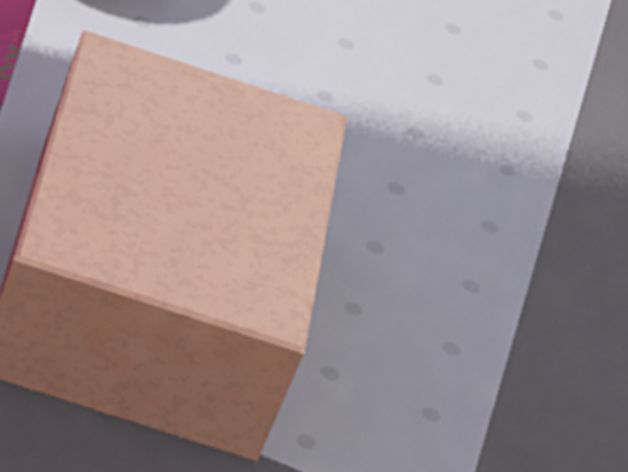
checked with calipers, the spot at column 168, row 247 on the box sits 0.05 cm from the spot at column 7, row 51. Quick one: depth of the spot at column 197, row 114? Approx. 0.588m
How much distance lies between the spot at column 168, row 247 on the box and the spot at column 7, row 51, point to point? 0.05 cm can't be right. It looks like about 0.05m.
